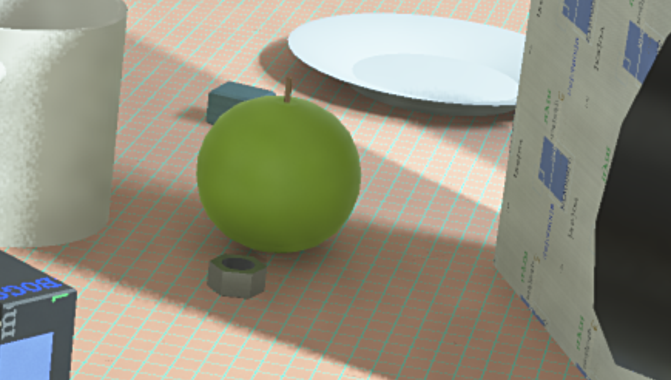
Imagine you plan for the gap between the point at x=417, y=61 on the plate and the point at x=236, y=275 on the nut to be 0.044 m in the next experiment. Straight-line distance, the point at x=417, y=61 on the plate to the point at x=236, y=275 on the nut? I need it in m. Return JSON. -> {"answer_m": 0.343}
